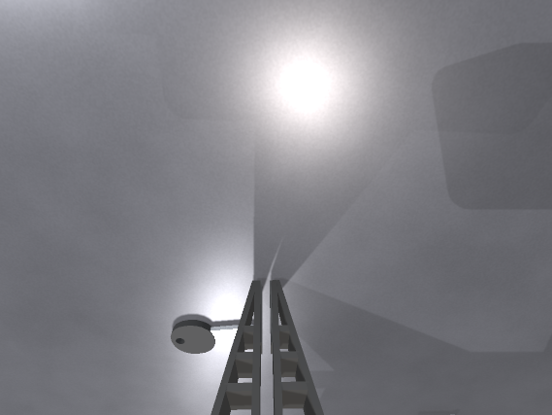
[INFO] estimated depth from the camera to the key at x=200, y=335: 14cm
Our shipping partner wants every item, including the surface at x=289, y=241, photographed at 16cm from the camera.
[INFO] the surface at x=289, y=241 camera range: 11cm
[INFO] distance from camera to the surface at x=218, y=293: 13cm
